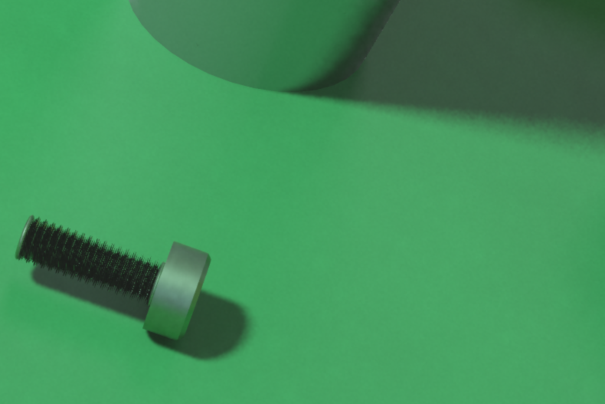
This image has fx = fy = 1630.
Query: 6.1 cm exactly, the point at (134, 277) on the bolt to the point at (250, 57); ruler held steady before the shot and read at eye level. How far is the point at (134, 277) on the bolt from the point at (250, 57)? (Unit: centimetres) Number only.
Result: 6.1
